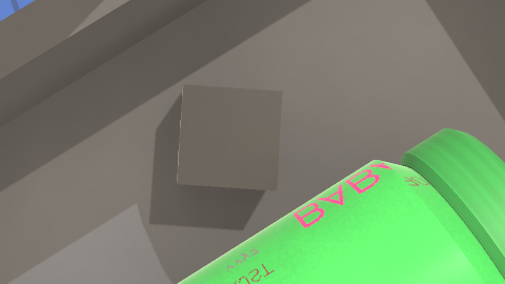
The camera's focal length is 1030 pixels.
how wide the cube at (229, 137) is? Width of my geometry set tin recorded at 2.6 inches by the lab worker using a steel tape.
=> roughly 0.9 inches
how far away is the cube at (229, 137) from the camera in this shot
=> roughly 9.8 inches
